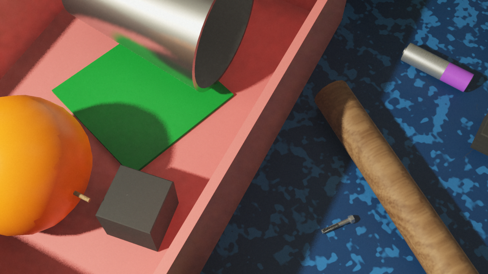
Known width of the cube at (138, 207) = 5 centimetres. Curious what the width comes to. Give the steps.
Real size = 5.0 cm (as stated)
So the width is 5.0 cm.
